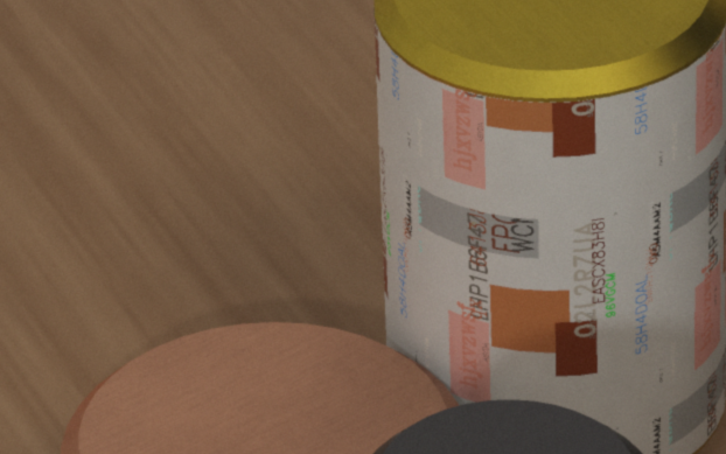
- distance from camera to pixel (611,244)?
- It's 103.3cm away.
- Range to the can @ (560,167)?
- About 102cm.
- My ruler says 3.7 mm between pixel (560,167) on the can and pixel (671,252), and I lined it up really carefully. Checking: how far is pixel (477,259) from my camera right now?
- 103.8cm or so.
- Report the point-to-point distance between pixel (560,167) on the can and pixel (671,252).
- It looks closer to 3.7cm, so I'd double-check that 3.7 mm.
